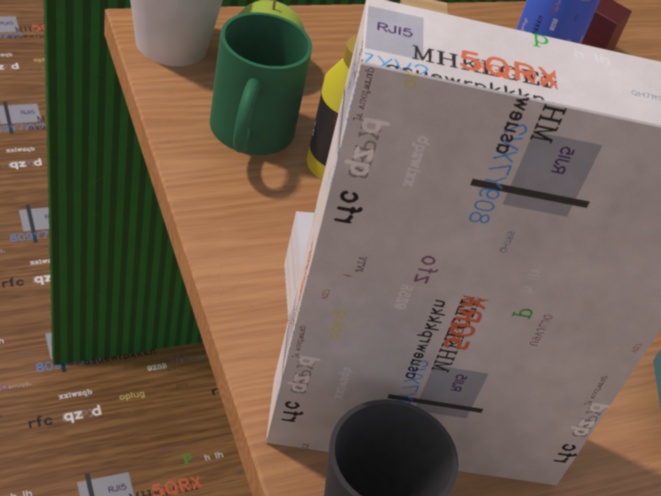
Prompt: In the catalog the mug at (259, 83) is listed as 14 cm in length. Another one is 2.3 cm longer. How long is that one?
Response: 16.3 cm

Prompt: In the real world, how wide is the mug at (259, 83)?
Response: 8.5 cm

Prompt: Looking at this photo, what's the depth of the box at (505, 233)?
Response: 64.4 cm

